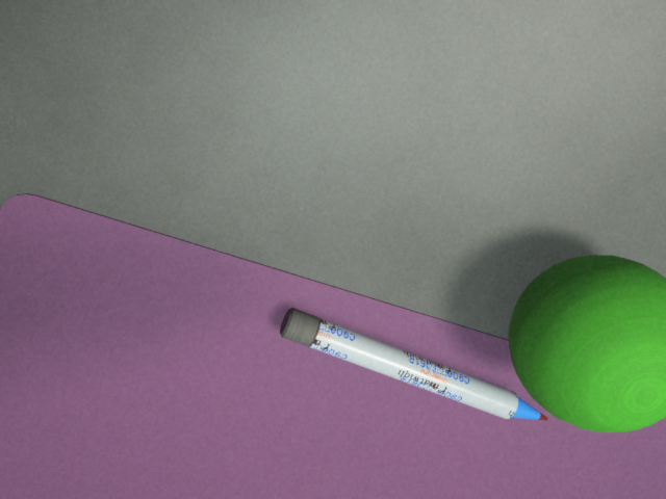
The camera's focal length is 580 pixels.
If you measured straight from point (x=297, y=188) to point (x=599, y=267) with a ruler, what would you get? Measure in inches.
4.5 in
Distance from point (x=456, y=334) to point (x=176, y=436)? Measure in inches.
5.4 in
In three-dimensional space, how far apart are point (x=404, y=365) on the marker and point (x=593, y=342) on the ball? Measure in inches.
3.2 in
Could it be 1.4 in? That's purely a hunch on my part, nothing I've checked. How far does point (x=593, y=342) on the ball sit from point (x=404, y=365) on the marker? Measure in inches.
3.2 in
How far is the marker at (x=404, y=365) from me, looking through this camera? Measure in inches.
9.8 in
